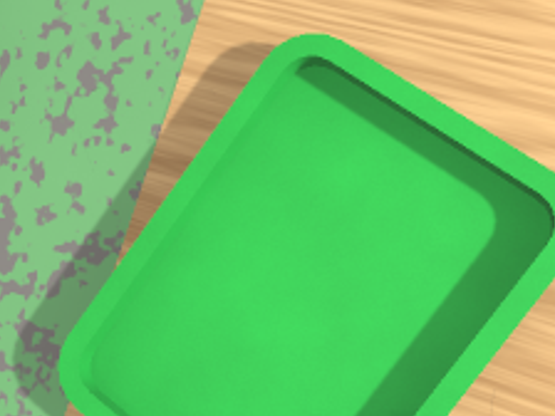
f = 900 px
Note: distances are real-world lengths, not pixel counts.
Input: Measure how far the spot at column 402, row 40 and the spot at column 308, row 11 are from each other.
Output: 29 mm
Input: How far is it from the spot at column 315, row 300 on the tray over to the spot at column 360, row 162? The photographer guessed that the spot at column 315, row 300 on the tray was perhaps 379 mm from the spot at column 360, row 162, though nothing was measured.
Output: 40 mm
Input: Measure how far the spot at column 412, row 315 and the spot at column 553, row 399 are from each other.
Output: 41 mm
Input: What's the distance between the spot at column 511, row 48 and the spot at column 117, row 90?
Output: 114 mm
